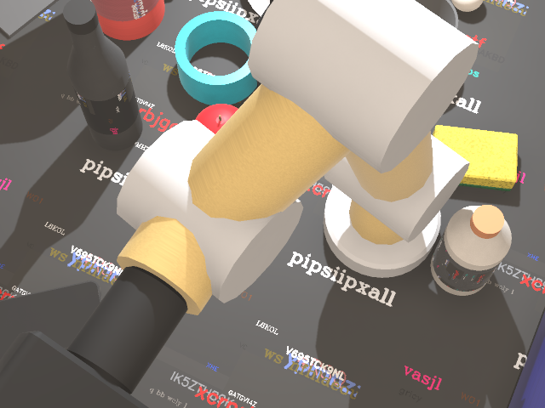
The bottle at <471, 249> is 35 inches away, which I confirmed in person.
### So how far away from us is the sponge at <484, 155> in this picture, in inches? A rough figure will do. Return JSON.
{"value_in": 40}

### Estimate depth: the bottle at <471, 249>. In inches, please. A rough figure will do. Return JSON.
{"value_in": 35}

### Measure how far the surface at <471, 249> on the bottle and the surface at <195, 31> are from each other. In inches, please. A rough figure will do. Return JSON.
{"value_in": 16}

